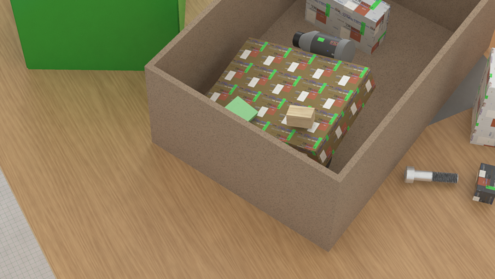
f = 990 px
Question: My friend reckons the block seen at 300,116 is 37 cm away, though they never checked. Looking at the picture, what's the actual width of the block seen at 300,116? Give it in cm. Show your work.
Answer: Distance ≈ 170.0 cm
Opposite edges: (286, 115), (314, 118)
Span in pixels = √((314 - 286)² + (118 - 115)²) = 28 px
True span = distance · span in pixels / focal length = 170.0 · 28 / 990 = 4.8 cm
